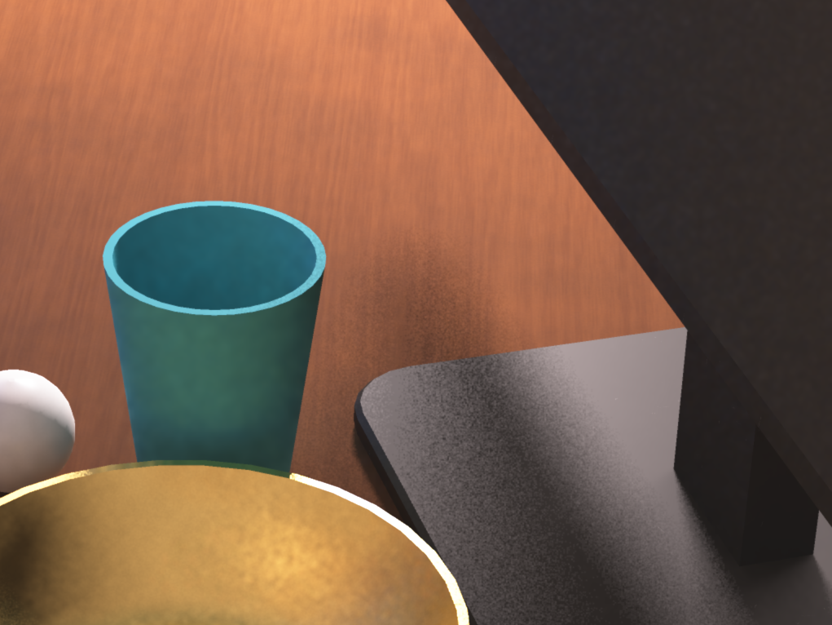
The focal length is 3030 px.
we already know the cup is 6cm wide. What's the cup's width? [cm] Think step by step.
Physical span ≈ 6.0 cm (given)
No estimate is needed, so the answer is 6.0 cm.
